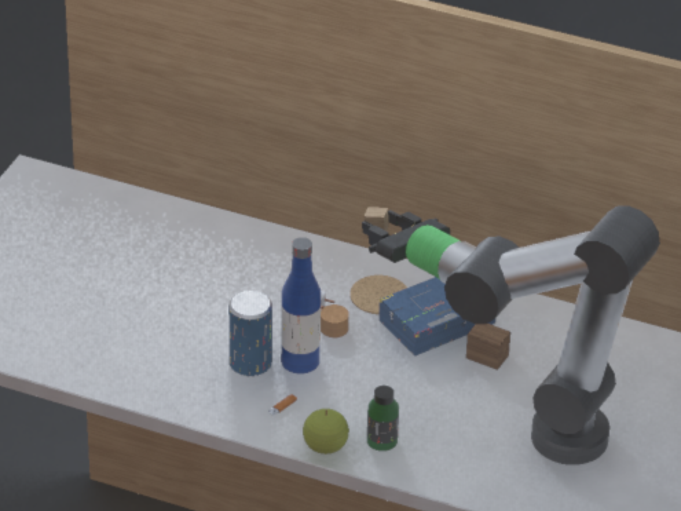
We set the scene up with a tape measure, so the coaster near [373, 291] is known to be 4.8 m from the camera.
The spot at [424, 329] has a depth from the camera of 4.6 m.
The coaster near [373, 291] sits 4.8 m from the camera.
